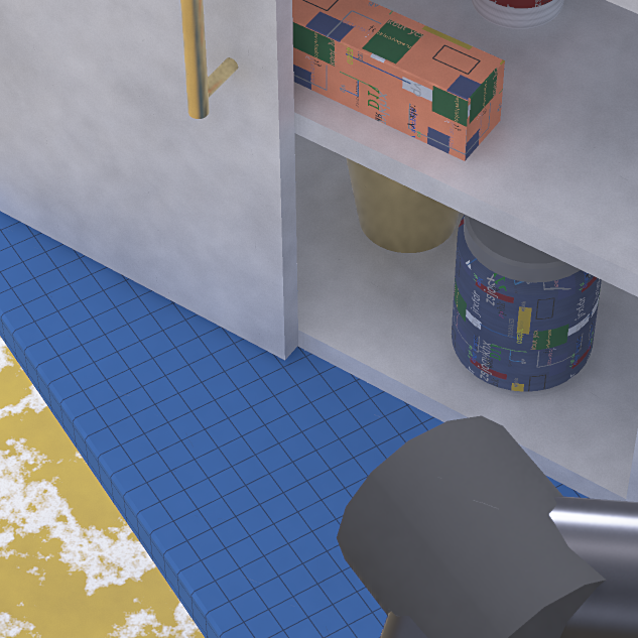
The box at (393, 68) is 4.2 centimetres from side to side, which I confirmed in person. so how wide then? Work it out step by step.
Real size = 4.2 cm (as stated)
There's nothing to calculate: the width is 4.2 cm.
